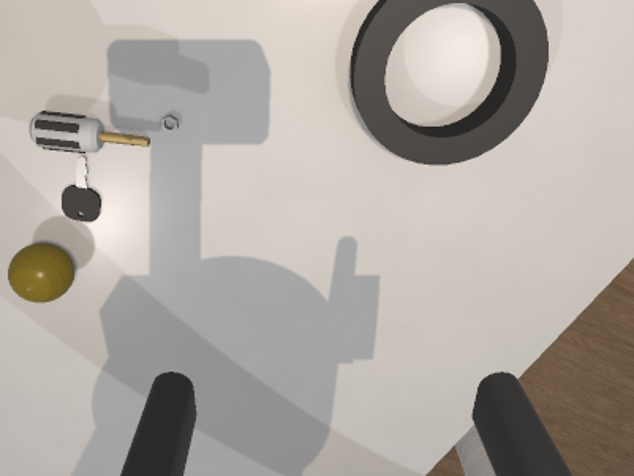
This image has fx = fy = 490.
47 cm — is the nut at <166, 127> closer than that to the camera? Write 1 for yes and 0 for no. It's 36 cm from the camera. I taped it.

1

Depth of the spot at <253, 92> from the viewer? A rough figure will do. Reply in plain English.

The distance from the camera to the spot at <253, 92> is 35 cm.

